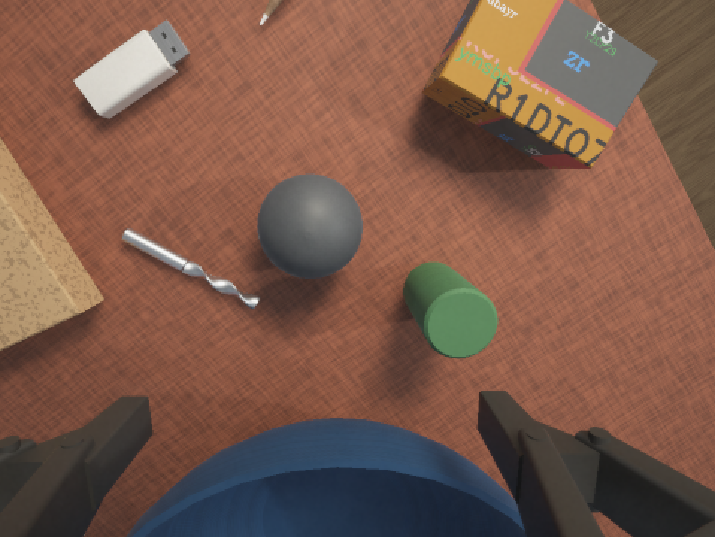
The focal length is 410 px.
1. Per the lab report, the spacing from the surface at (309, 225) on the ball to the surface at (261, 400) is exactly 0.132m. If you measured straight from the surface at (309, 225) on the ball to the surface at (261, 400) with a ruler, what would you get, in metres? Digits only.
0.132
